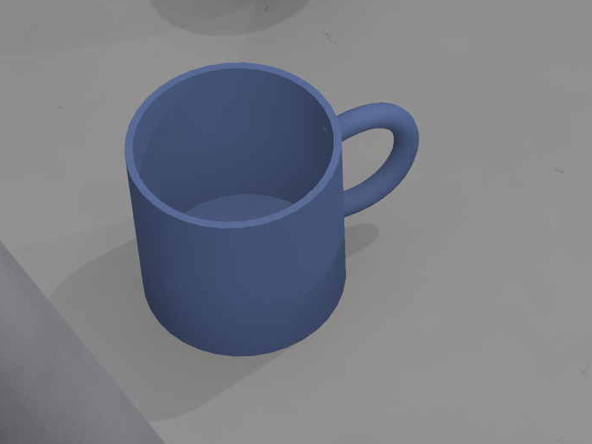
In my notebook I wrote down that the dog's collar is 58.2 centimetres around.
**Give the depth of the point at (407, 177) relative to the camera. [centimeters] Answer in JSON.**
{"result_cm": 99.5}

